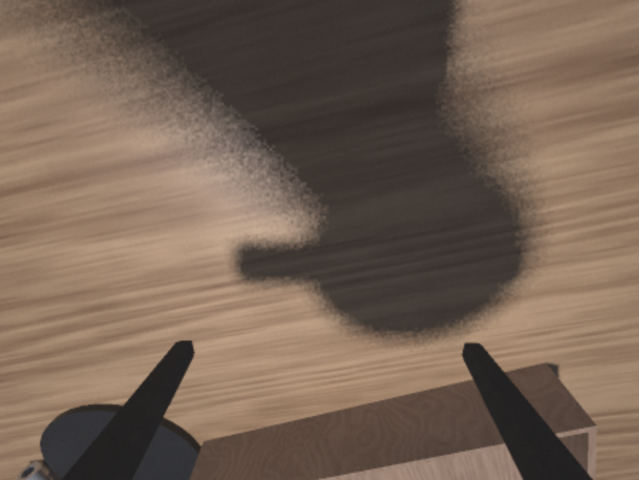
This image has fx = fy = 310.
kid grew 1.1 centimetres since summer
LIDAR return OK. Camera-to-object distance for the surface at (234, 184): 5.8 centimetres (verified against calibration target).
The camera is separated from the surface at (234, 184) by 5.8 centimetres.
